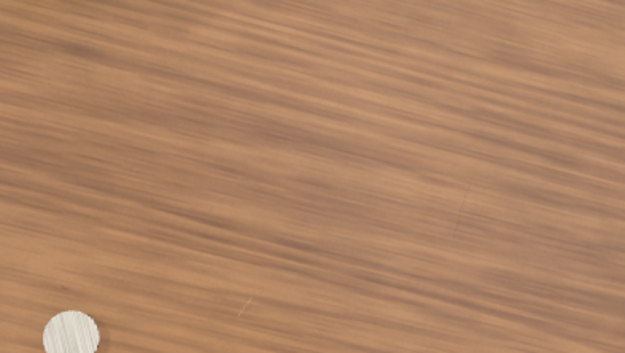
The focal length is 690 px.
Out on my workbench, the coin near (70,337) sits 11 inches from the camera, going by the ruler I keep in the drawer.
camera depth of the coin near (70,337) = 11 inches
